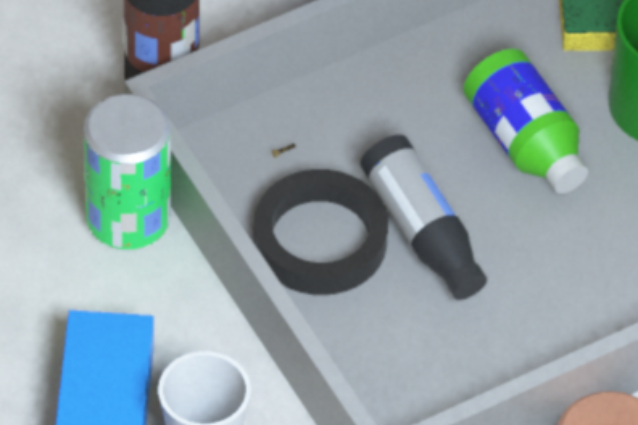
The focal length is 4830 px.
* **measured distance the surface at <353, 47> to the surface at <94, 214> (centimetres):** 28
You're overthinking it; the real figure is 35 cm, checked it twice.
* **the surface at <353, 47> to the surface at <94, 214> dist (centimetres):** 35
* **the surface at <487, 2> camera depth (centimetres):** 497
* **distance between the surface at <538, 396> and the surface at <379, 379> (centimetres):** 18
